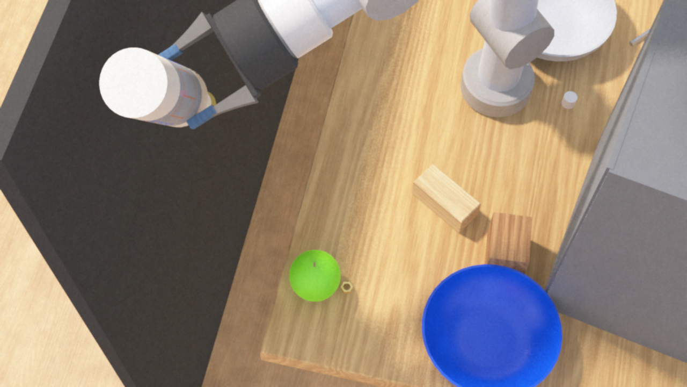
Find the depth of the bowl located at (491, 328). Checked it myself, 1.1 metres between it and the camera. 1.1 metres.
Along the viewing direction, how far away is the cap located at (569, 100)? 1.221 metres.
